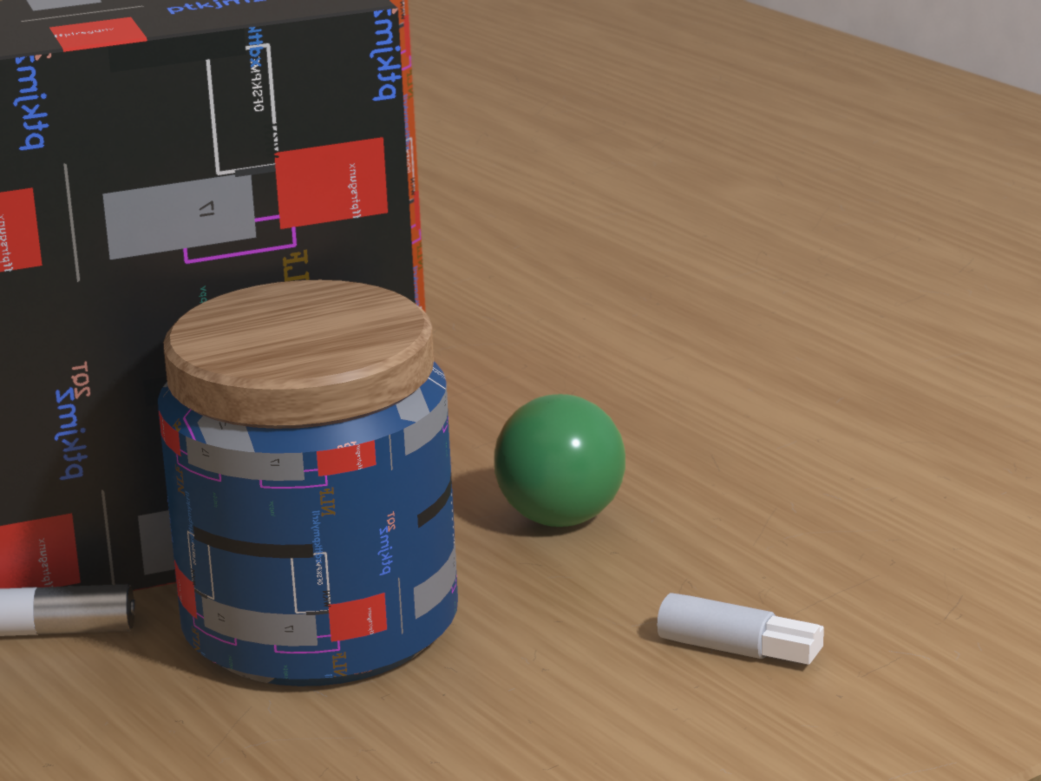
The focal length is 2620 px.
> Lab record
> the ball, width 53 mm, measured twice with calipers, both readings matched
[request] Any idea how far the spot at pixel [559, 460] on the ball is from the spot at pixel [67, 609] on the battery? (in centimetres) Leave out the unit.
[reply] 20.2
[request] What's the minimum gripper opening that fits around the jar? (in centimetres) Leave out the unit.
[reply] 10.4
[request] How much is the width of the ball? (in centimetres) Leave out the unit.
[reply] 5.3
